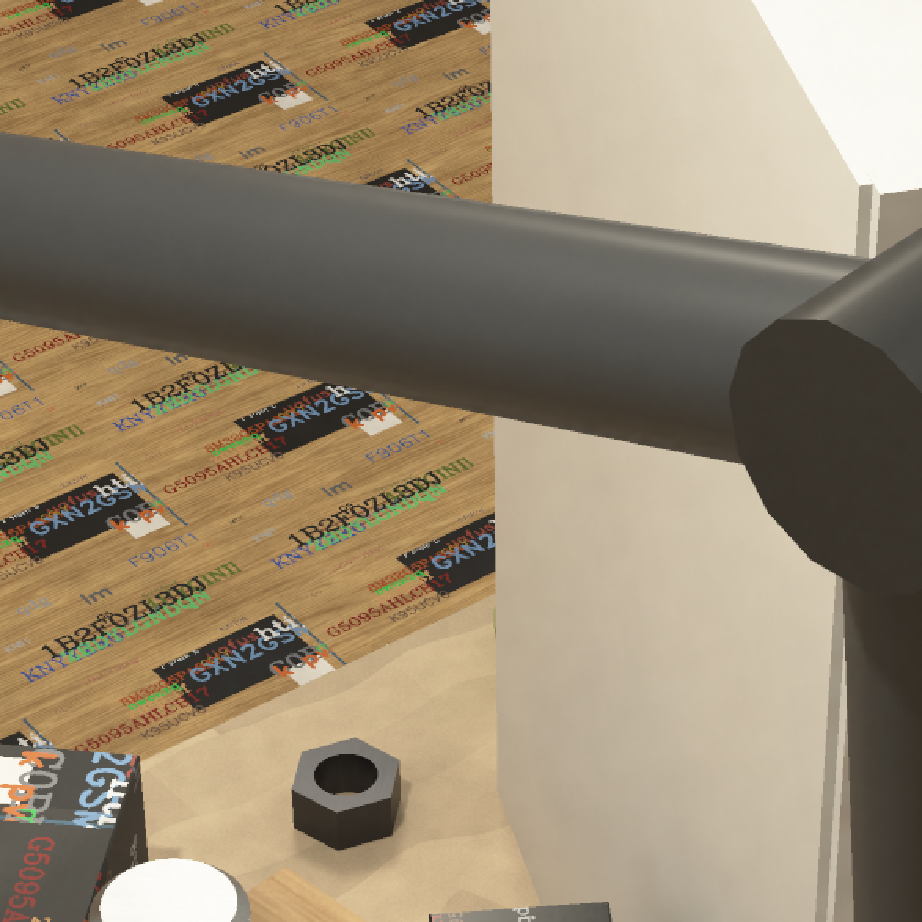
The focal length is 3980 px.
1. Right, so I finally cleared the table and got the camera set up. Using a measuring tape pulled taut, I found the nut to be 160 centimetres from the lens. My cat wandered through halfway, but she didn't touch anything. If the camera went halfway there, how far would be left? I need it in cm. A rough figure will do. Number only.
80
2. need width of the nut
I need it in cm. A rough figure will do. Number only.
4
